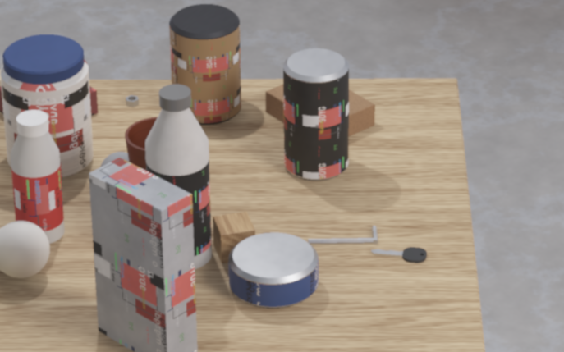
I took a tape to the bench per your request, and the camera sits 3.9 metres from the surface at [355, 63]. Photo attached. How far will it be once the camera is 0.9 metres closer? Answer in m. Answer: 3 metres
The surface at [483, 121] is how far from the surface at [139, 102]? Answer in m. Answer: Approximately 1.59 metres
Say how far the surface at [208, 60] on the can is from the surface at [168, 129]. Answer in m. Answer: Approximately 0.23 metres
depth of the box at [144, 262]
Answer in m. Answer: Approximately 1.83 metres
